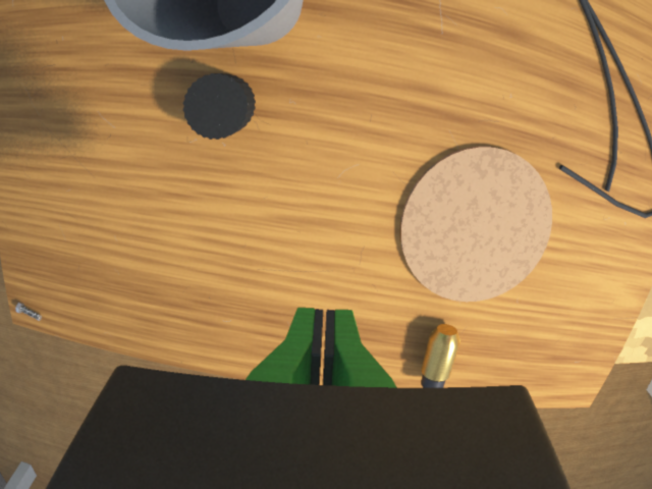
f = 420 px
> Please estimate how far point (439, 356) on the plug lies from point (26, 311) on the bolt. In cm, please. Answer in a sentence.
Measured in 3D, the distance from point (439, 356) on the plug to point (26, 311) on the bolt is 30.9 centimetres.
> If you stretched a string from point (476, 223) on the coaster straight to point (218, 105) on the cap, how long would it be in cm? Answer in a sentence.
The 3D distance between point (476, 223) on the coaster and point (218, 105) on the cap comes to 16.1 centimetres.
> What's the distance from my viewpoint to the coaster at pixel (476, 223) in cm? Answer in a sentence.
The range from the camera to the coaster at pixel (476, 223) is 24.2 centimetres.
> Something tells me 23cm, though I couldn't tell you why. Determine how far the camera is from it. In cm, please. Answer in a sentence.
The coaster at pixel (476, 223) is at a depth of 24.2 centimetres.
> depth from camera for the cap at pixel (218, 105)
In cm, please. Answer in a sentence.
The distance from the camera to the cap at pixel (218, 105) is 19.9 centimetres.
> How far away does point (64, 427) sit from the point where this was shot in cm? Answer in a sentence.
Point (64, 427) is at a depth of 145.8 centimetres.
